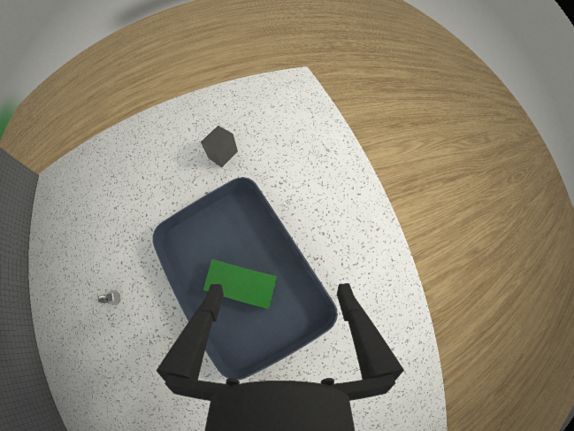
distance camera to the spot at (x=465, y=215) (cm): 110
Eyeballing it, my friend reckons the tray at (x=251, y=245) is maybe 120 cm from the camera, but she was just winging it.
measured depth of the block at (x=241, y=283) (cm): 24
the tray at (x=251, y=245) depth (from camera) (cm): 27
